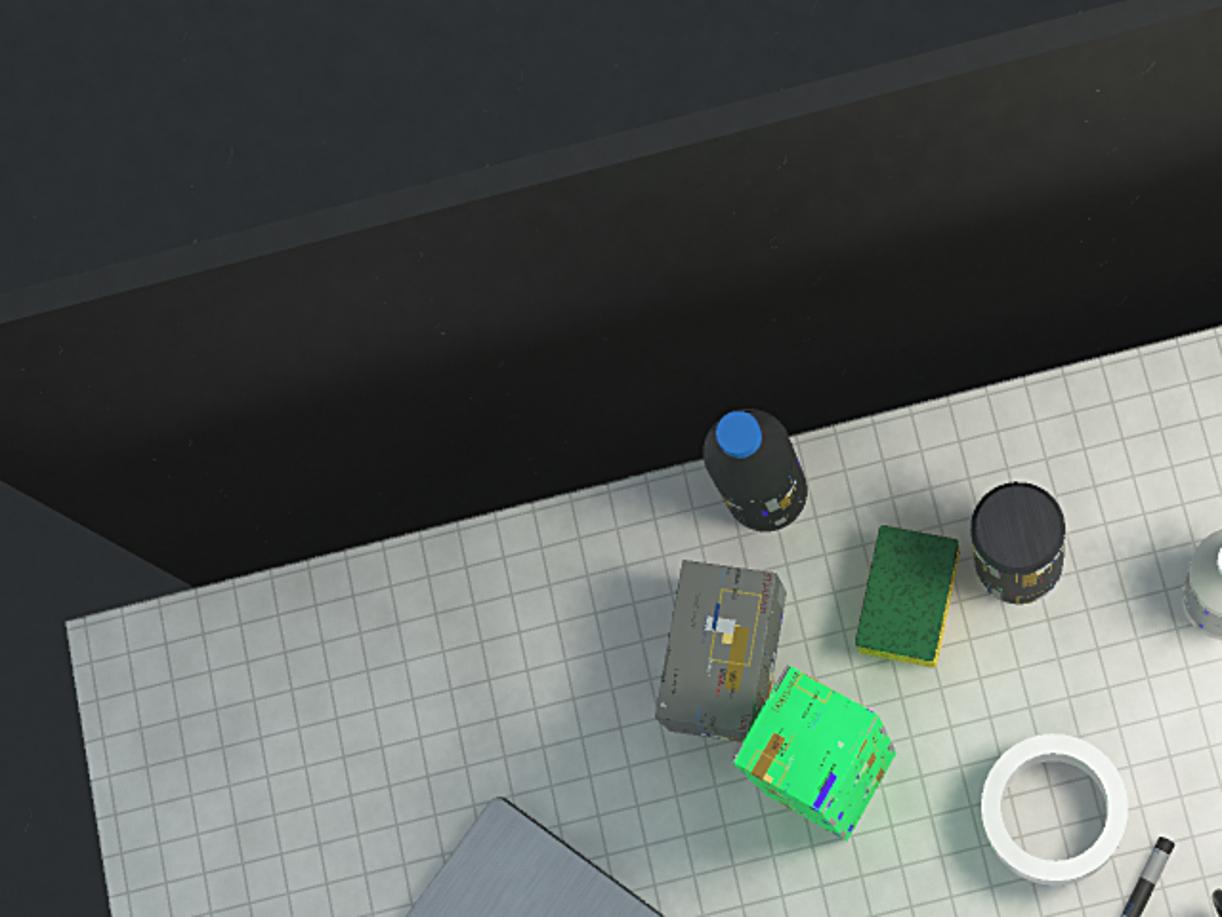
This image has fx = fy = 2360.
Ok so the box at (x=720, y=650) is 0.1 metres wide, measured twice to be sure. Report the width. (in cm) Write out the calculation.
Actual size = 10.0 cm, as given
So the width is 10.0 cm.
